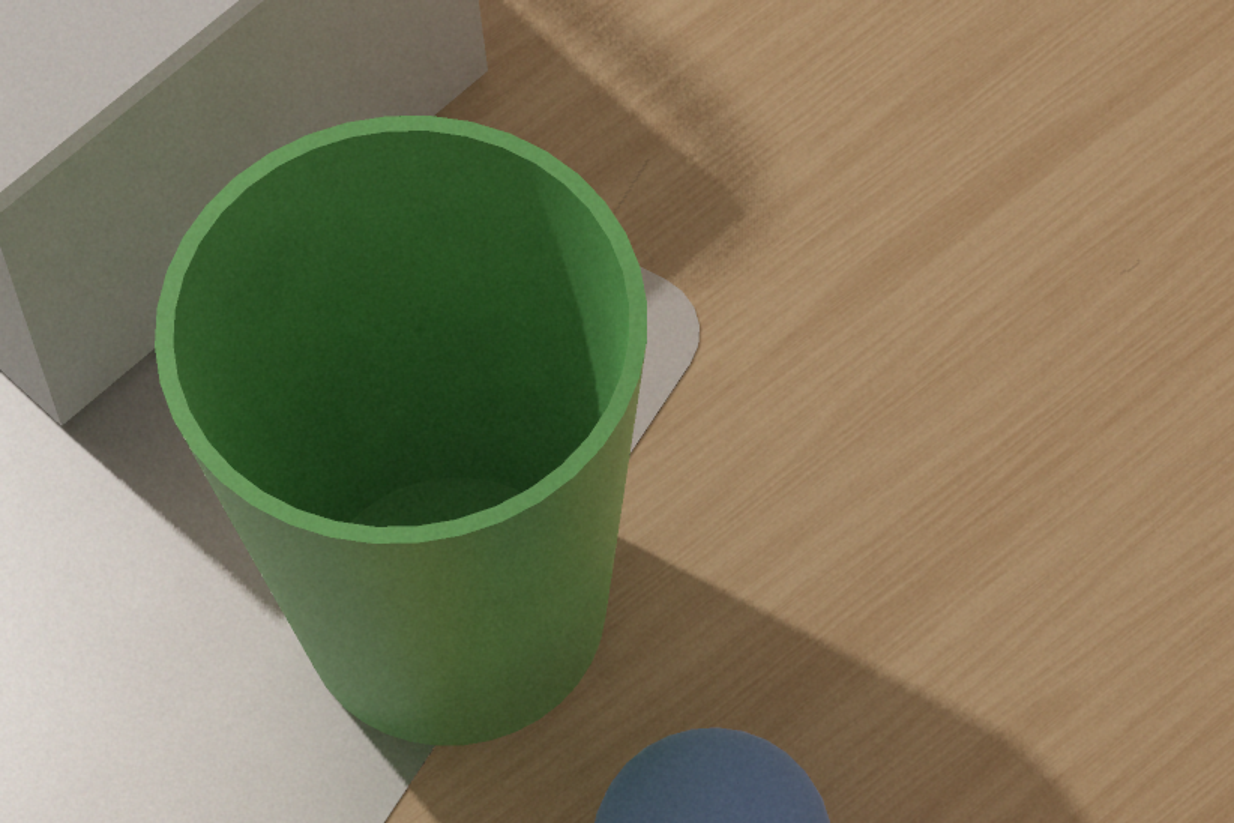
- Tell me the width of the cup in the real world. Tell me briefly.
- It's about 78 mm across.
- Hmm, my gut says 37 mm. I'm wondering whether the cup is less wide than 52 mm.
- nope
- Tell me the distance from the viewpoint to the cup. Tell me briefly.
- Estimated at 812 mm.
